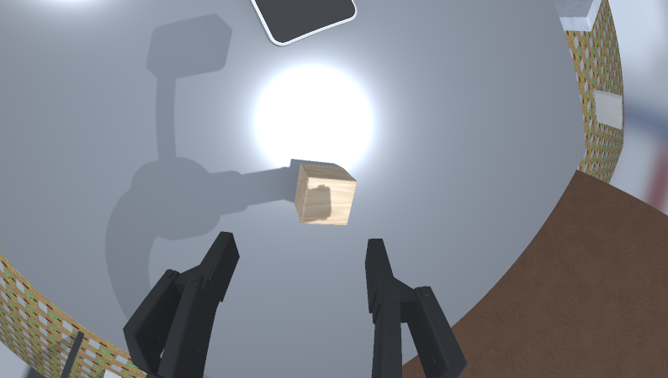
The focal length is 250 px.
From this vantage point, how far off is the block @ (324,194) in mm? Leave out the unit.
175
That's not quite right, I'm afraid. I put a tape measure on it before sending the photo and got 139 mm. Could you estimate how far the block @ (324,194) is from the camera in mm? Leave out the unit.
139
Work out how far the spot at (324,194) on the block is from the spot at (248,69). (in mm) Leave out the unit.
85
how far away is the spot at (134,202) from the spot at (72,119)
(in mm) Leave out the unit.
76
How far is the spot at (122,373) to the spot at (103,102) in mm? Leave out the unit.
1995
